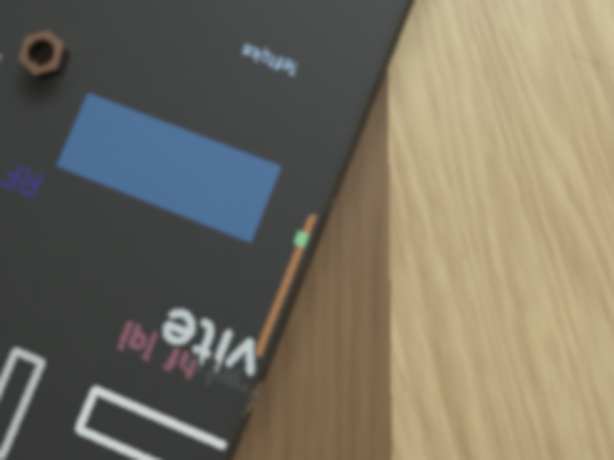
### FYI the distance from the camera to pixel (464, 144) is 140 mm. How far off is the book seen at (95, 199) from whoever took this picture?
Depth: 125 mm.

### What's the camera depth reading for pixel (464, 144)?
Using the given value, 140 mm.

